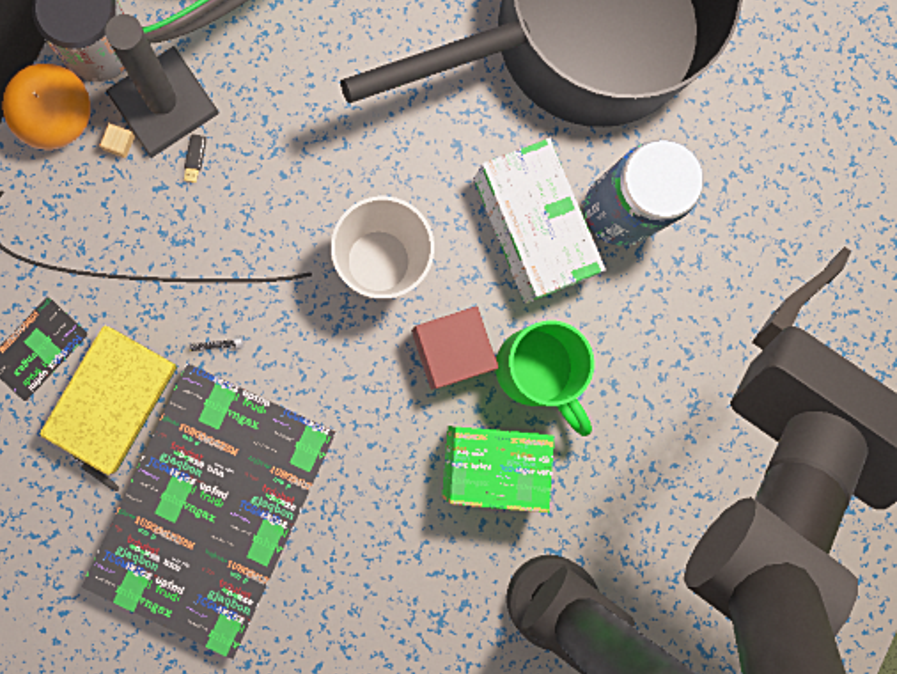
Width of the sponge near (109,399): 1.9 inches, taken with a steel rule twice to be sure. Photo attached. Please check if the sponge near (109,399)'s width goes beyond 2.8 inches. No.
